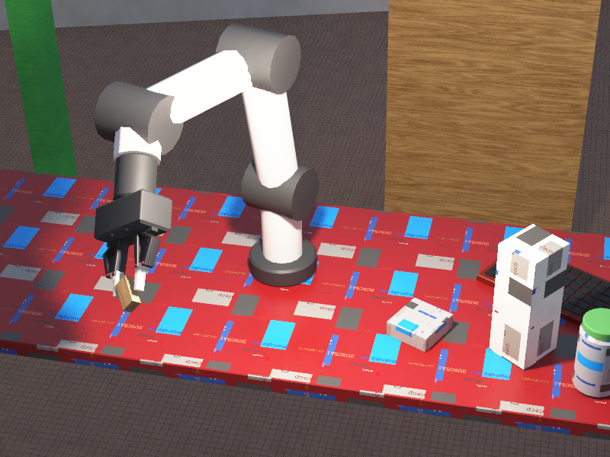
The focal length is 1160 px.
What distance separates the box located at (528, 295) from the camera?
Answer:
Around 1.75 metres.
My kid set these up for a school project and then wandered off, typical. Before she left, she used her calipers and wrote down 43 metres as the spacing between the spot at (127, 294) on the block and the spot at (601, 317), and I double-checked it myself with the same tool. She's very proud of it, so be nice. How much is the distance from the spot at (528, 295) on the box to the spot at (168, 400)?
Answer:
Around 1.62 metres.
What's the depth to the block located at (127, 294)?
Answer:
Around 1.64 metres.
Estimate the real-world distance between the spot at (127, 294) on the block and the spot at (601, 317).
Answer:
I think there's been a mix-up: it looks like 0.7 metres, not 43 metres.
